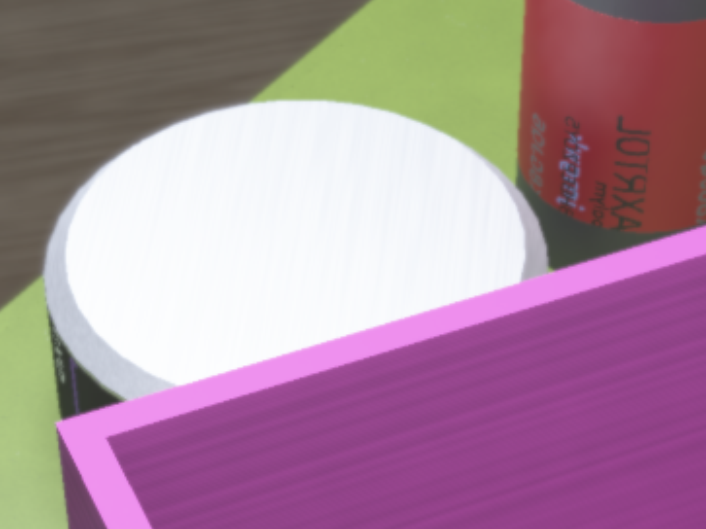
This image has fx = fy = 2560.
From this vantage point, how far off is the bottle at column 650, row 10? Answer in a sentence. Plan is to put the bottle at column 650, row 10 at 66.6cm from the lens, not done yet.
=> The bottle at column 650, row 10 is at a depth of 43cm.
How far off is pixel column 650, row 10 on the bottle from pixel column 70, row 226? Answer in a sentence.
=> The vector from pixel column 650, row 10 on the bottle to pixel column 70, row 226 has a length of 10.4cm.
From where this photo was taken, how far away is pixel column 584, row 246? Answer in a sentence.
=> The camera is separated from pixel column 584, row 246 by 46.8cm.
